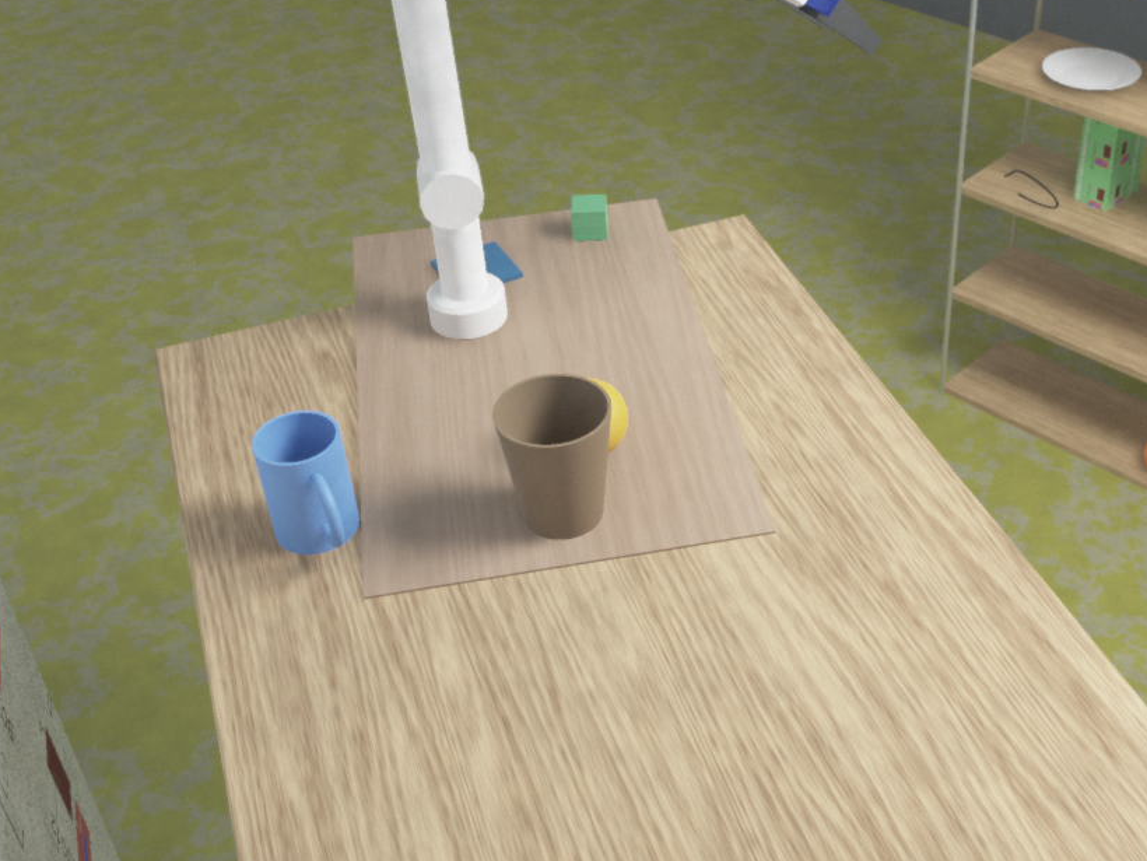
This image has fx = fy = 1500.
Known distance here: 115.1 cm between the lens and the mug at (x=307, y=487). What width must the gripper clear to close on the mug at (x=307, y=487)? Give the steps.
Depth ≈ 115.1 cm (given)
Opposite edges: (264, 493), (348, 472)
Apparent span = √((348 − 264)² + (493 − 472)²) = 87 px
Physical span = depth × apparent span / focal length = 115.1 × 87 / 1500 = 6.7 cm
